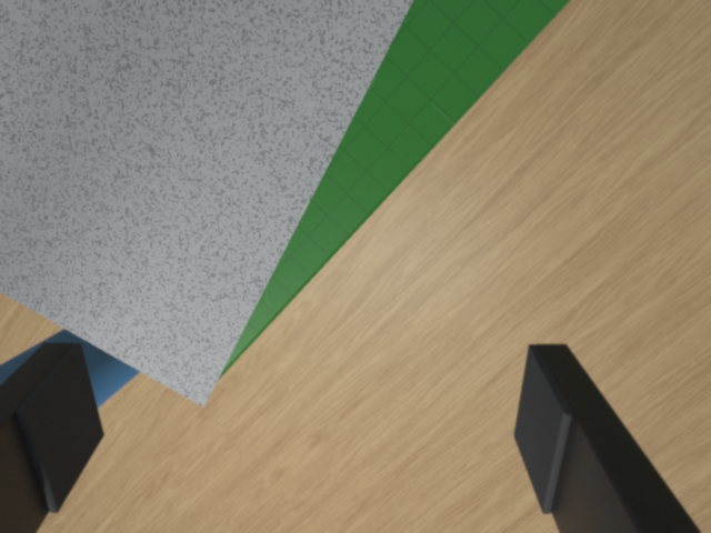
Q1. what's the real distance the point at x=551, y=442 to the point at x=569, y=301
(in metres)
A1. 1.23

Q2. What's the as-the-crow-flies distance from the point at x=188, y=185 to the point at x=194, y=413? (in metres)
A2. 1.28

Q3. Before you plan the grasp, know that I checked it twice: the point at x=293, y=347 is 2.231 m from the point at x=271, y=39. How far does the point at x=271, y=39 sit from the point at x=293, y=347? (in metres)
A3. 2.231

